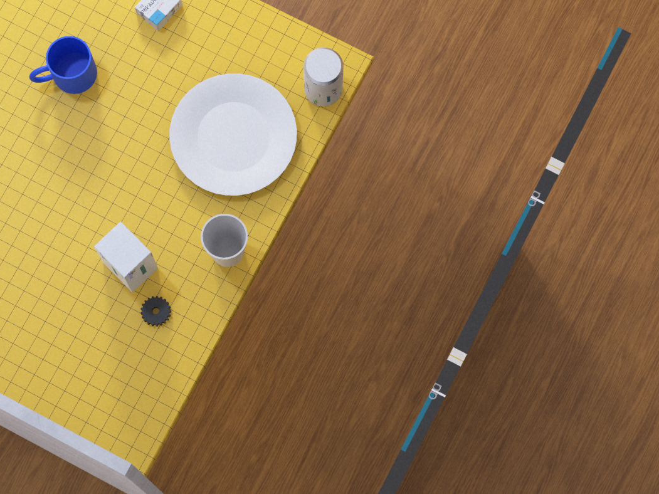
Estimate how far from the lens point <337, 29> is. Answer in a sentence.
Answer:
I'd estimate 12.1 ft.
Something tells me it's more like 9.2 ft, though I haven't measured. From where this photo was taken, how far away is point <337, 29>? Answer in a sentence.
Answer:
It's about 12.1 ft away.
